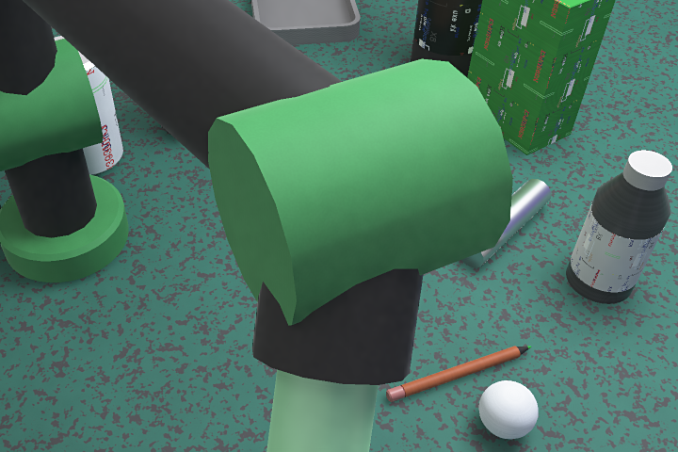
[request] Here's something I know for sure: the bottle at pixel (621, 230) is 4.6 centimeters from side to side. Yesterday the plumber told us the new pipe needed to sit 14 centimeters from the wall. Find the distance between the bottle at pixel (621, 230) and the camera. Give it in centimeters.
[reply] Depth: 49.2 centimetres.
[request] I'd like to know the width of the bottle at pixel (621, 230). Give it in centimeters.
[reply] According to the information above, 4.6 centimetres.
